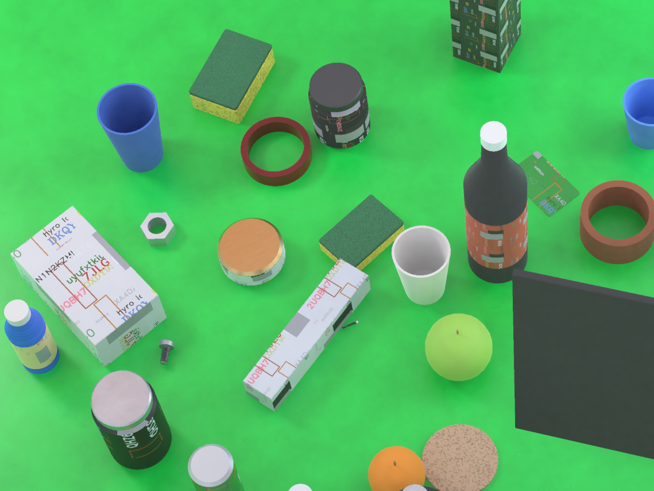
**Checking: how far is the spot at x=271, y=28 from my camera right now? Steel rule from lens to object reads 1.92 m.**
1.92 m, going by the figure you gave.

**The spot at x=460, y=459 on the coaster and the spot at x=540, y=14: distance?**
It comes to 0.48 m.

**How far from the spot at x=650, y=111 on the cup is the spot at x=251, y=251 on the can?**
It comes to 0.41 m.

